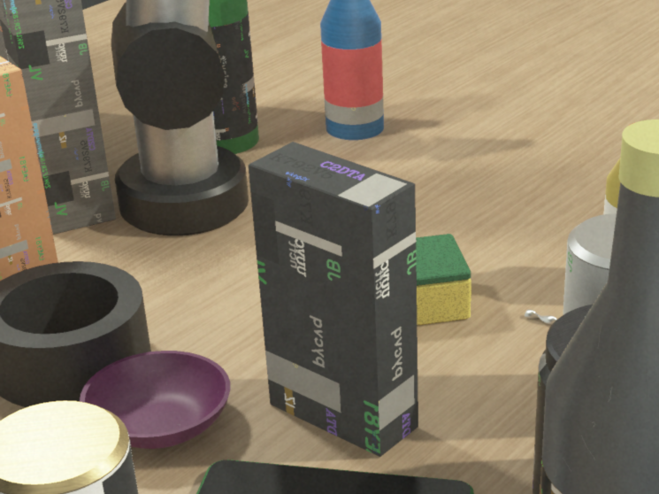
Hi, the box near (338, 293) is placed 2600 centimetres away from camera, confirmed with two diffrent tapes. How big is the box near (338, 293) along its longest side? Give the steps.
2600 centimetres can't be right, so I'll go by the picture.
Distance ~ 79.9 cm
Edge pixels: (331, 155), (335, 435)
Size in the image = sqrt((335 - 331)**2 + (435 - 155)**2) = 280 px
Focal length ~ 1340 px
Actual size = distance * size in the image / focal length = 79.9 * 280 / 1340 = 16.7 cm
